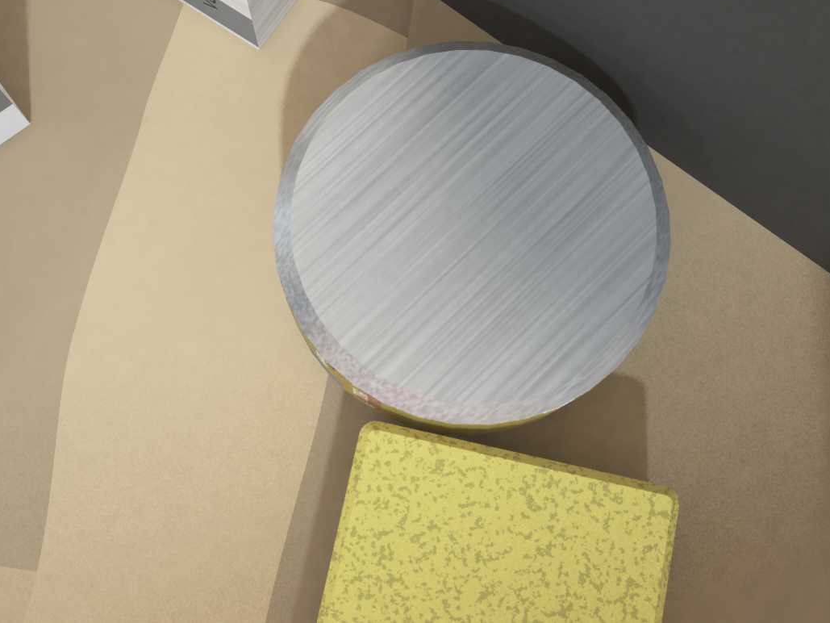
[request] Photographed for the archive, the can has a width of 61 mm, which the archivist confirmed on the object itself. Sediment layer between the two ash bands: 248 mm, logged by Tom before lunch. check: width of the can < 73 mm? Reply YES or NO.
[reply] YES
